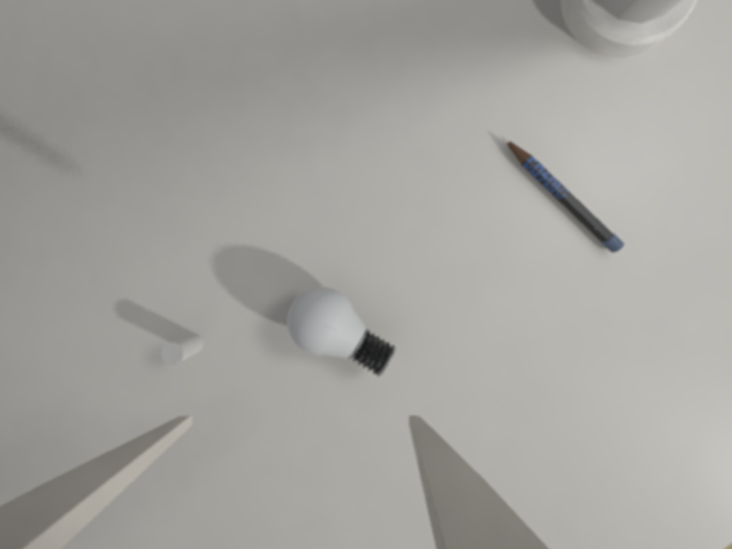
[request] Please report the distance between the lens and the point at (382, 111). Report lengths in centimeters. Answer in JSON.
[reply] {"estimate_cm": 27.8}
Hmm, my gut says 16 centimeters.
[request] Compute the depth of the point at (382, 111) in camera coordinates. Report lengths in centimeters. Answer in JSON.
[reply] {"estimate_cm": 27.8}
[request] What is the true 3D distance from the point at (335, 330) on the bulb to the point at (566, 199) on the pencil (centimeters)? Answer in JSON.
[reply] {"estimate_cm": 19.4}
